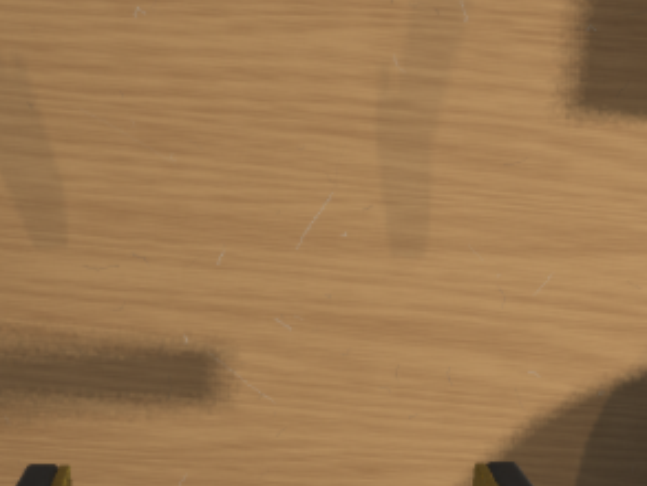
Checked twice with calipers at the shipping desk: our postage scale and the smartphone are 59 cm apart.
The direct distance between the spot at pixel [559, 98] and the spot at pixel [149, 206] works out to 10 cm.
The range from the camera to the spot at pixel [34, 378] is 18 cm.
